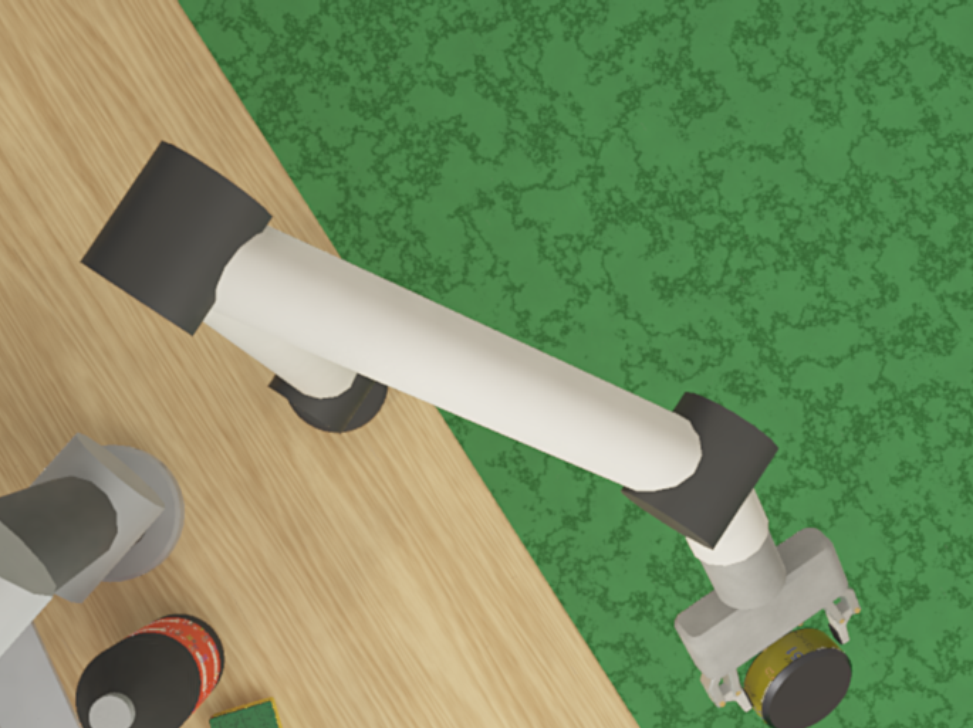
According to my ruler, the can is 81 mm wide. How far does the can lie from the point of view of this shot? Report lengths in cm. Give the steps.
Physical span: about 8.1 cm, as given
Edges: (758, 713), (837, 647)
Span in the image = sqrt((837 - 758)^2 + (713 - 647)^2) = 103 px
Focal length: about 1370 px
Depth = focal length * physical span / span in the image = 1370 * 8.1 / 103 = 107.7 cm
